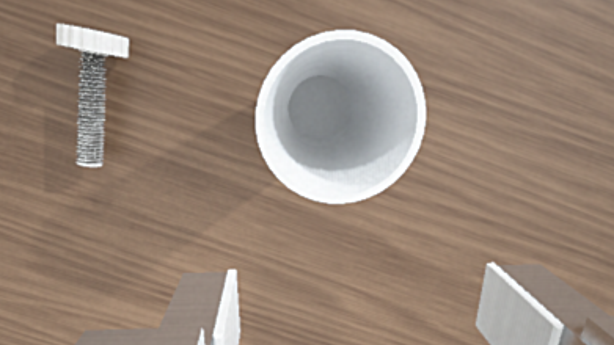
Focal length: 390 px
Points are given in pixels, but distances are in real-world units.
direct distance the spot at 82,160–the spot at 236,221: 10.9 cm.
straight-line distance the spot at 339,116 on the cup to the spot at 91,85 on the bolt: 15.6 cm.
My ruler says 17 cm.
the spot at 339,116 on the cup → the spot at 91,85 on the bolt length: 17 cm.
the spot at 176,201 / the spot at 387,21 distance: 20.3 cm.
